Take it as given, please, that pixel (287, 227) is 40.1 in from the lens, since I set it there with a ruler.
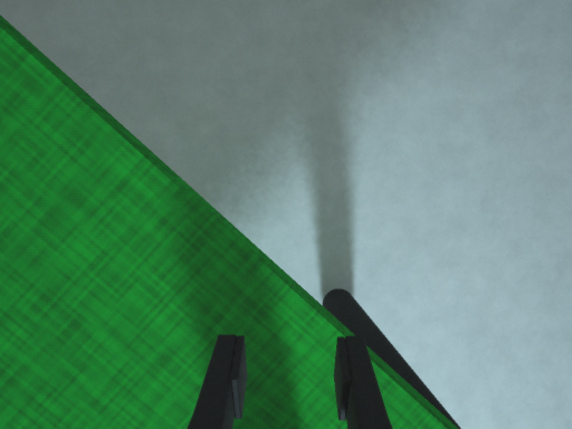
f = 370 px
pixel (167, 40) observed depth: 37.9 in.
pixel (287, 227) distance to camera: 40.1 in.
